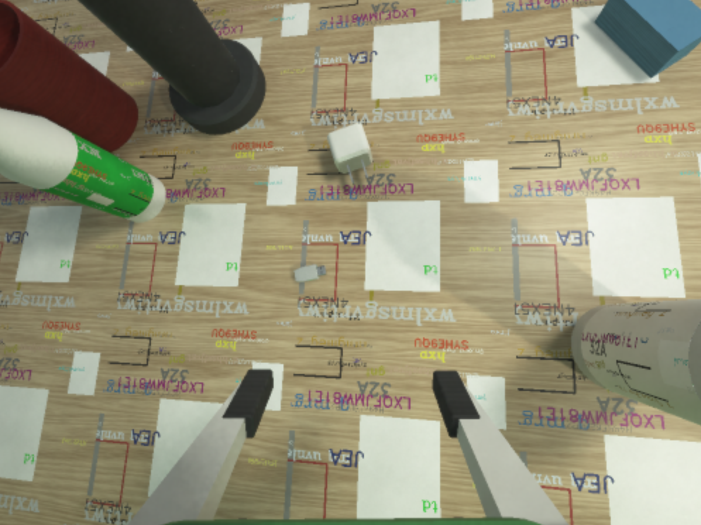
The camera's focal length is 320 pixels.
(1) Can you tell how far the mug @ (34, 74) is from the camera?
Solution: About 0.256 metres.
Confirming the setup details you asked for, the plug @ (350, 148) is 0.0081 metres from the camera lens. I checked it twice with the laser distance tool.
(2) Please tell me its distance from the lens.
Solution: That 0.0081 metres doesn't fit this picture. I'd estimate 0.263 metres.
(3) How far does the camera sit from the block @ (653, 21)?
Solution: About 0.232 metres.
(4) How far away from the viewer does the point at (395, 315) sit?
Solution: About 0.261 metres.
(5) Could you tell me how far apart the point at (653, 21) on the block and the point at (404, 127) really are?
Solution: About 0.196 metres.
